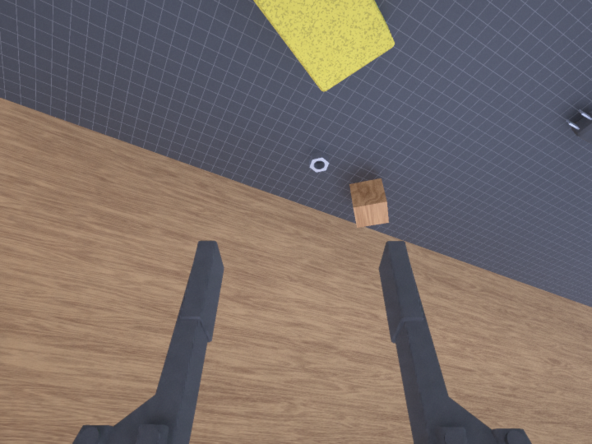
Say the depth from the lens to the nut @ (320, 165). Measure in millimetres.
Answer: 409 mm.
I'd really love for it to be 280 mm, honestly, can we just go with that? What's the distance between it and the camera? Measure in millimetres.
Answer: 409 mm.
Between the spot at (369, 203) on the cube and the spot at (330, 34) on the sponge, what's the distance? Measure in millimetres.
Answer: 196 mm.
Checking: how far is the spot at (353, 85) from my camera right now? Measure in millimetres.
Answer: 339 mm.
